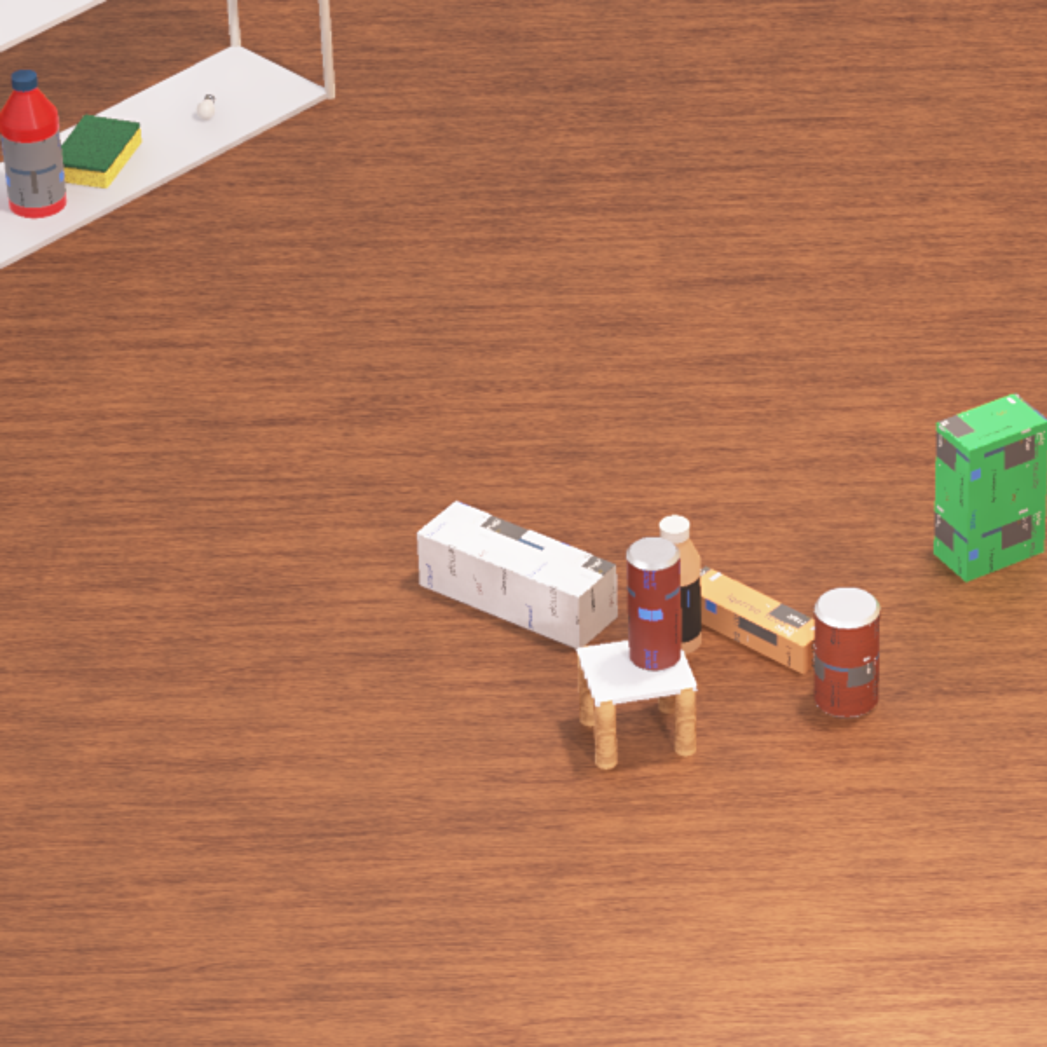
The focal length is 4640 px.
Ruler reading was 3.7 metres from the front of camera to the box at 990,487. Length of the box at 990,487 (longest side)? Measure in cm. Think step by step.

Depth ≈ 370.0 cm (from the question)
Endpoints: (989, 573), (993, 402)
Span in the image = √((993 - 989)² + (573 - 402)²) = 171 px
Real span = depth × span in the image / focal length = 370.0 × 171 / 4640 = 13.6 cm
